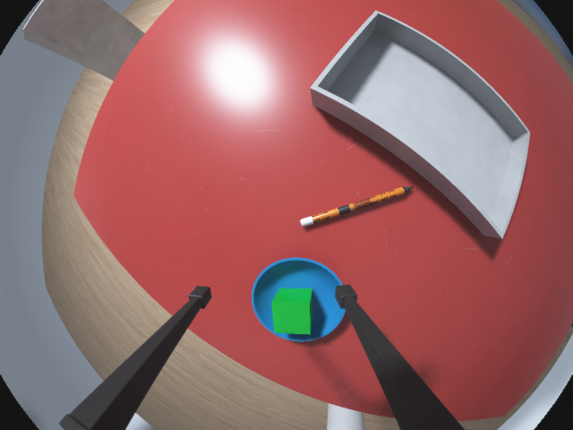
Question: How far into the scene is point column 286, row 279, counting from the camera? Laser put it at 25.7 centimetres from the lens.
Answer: 25.7 centimetres.

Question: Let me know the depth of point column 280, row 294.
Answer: 23.6 centimetres.

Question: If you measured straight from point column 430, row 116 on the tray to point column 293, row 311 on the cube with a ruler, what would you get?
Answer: 31.2 centimetres.

